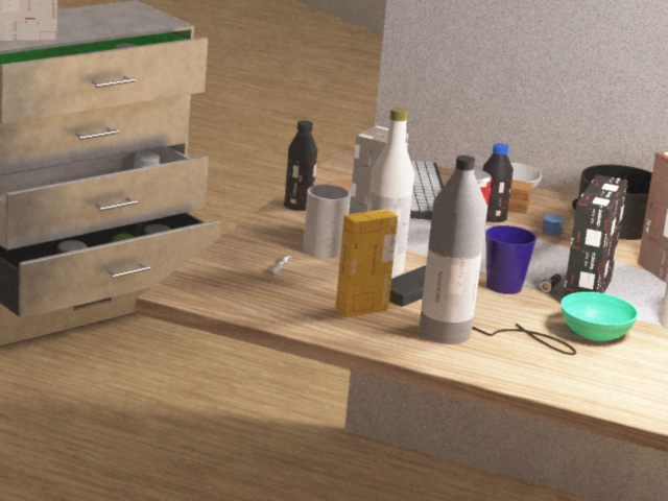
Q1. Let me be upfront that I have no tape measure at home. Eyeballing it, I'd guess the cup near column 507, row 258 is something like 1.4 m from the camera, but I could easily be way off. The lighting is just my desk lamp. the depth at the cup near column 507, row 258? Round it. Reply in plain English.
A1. Looks like 3 m.

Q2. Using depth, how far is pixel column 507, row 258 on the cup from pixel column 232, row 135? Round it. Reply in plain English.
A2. Roughly 3.3 m in a straight line.

